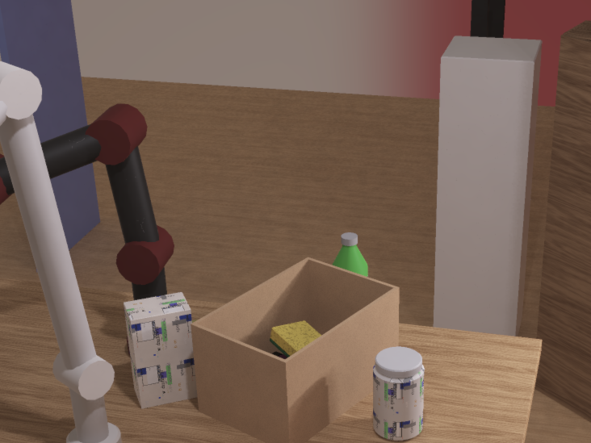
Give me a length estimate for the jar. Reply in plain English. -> Along its longest axis, the jar measures 0.15 metres.
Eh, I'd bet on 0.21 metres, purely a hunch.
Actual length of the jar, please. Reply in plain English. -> The span of the jar along its longest direction is 0.15 metres.
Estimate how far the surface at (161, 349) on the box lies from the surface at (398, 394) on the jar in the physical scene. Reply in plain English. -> The 3D distance between the surface at (398, 394) on the jar and the surface at (161, 349) on the box comes to 0.41 metres.
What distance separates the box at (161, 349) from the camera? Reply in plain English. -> The distance between the lens and the box at (161, 349) is 1.78 metres.
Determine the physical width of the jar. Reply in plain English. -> The width of the jar is 0.08 metres.
